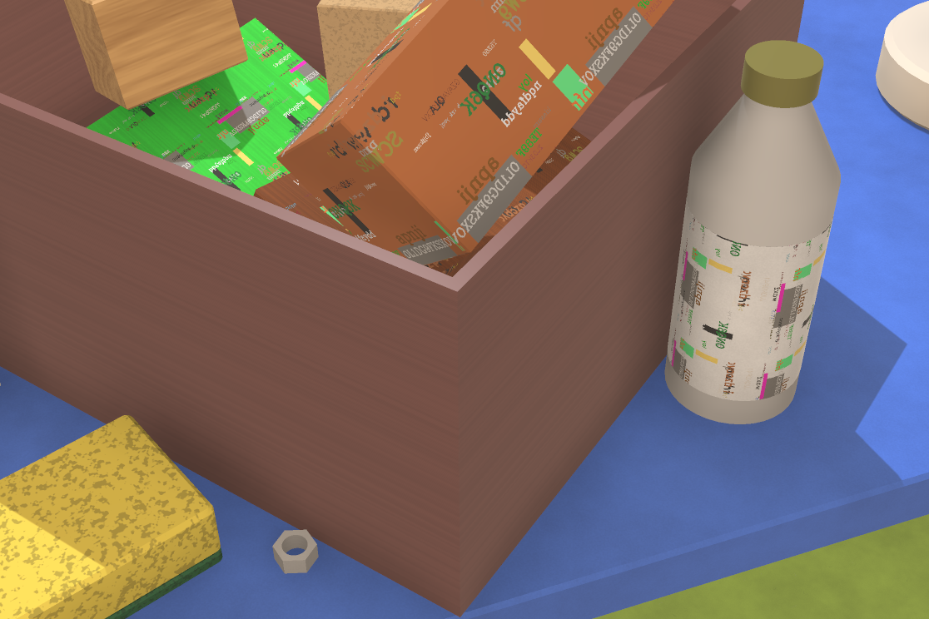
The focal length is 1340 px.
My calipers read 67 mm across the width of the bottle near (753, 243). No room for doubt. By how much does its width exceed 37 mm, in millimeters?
30 mm
